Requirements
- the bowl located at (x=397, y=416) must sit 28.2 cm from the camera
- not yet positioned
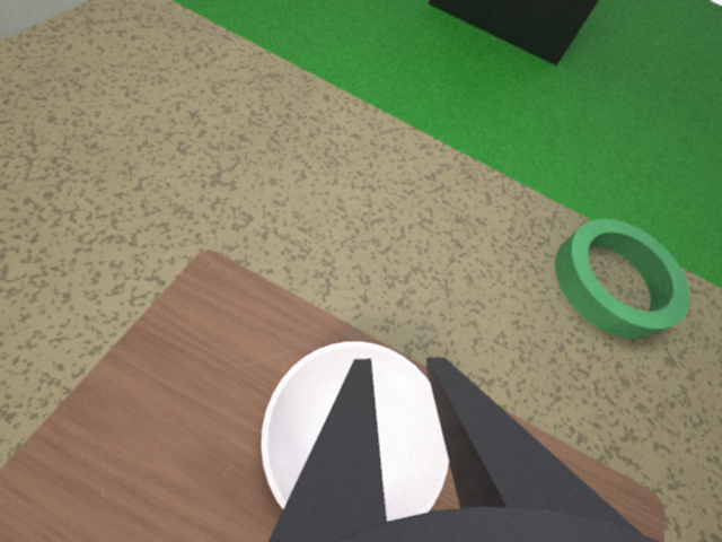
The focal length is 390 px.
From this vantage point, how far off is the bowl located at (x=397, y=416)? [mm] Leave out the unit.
255
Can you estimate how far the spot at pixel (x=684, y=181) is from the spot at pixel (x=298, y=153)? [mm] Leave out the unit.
2305
